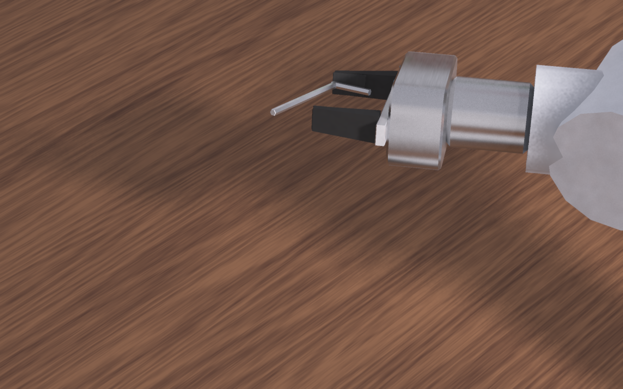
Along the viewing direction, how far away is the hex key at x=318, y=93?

878mm

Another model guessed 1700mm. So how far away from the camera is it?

878mm

